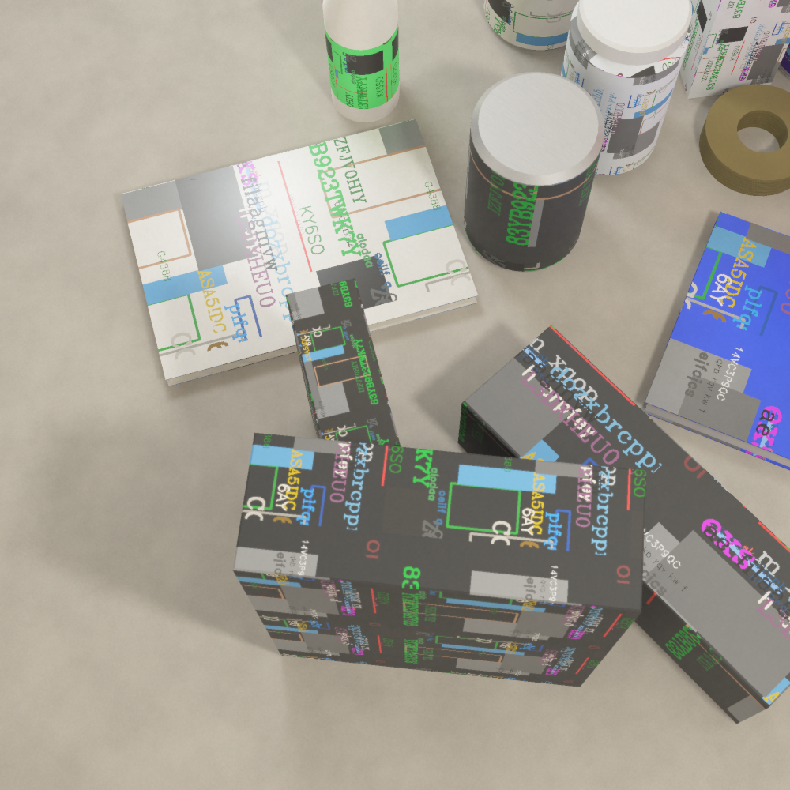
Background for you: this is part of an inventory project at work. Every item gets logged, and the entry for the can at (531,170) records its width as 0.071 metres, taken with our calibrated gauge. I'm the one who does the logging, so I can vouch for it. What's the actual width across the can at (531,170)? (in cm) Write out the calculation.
Actual span: about 7.1 cm (as stated)
No estimate is needed, so the answer is 7.1 cm.
